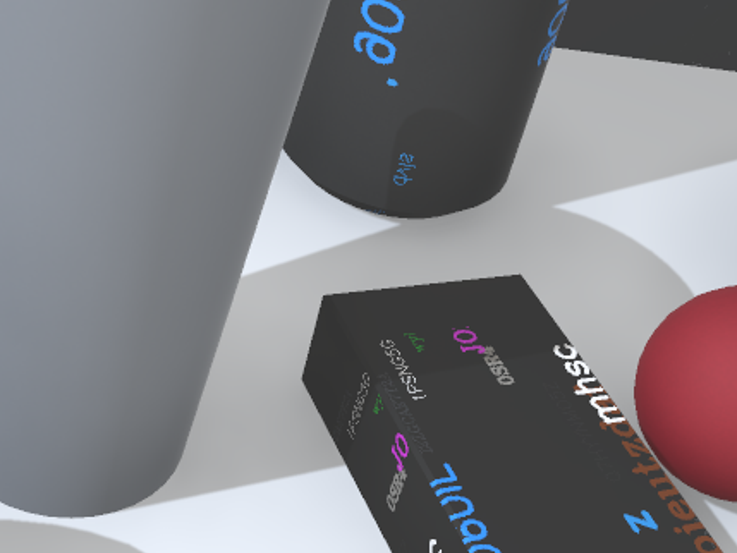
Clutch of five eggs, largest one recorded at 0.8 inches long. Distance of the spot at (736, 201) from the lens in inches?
~15 inches
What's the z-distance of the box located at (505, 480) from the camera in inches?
~9.6 inches
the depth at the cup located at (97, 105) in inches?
~7.3 inches
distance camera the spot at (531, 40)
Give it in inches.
~12.4 inches
